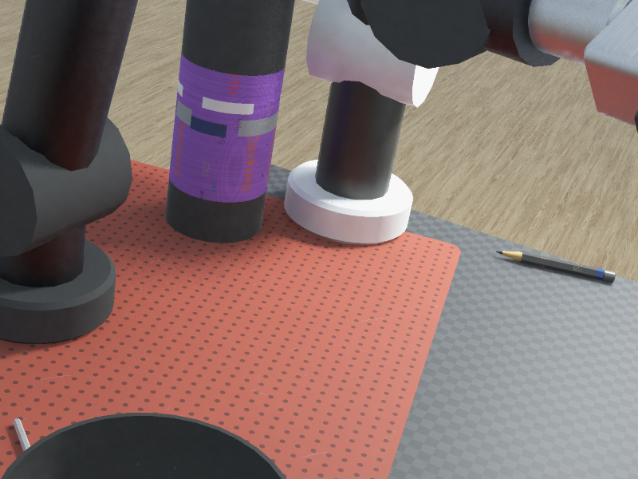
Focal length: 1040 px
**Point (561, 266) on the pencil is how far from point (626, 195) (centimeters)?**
285 cm

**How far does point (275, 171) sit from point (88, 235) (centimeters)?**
24.5 cm

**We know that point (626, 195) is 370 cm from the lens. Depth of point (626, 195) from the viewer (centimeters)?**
370 cm

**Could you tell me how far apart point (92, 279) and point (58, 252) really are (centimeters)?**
3.9 cm

